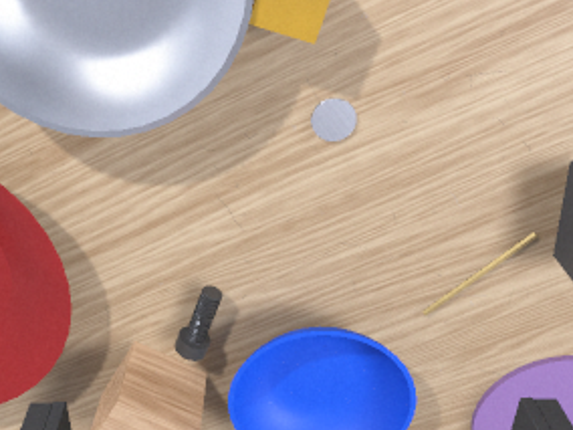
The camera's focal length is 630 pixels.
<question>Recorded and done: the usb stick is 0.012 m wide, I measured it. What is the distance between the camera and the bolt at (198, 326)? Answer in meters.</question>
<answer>0.34 m.</answer>
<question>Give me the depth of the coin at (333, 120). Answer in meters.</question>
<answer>0.3 m.</answer>
